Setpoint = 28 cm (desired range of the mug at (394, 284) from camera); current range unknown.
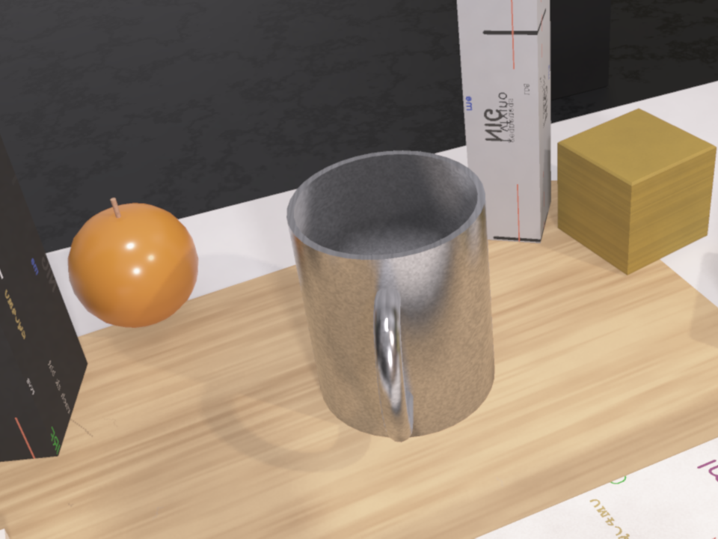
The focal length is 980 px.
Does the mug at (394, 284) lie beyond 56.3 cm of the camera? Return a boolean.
false
